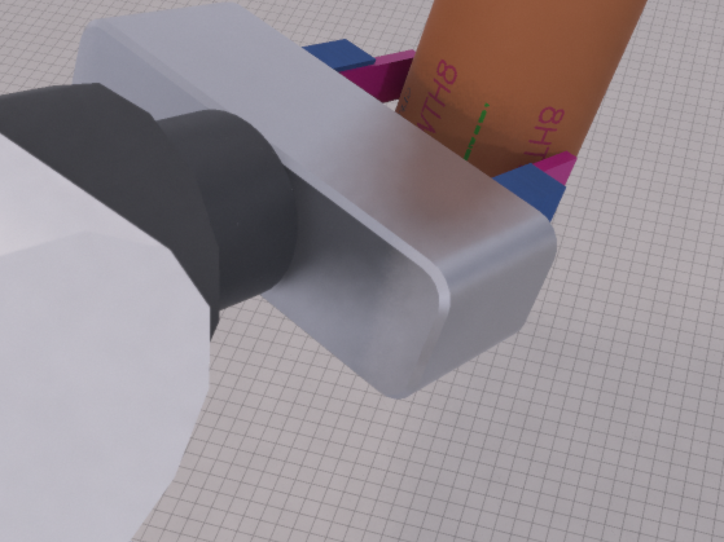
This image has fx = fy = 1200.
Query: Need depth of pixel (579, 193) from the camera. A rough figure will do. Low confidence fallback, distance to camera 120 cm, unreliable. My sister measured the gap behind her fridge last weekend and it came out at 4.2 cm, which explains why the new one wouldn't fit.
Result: 199 cm
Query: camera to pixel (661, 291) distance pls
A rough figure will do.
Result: 185 cm
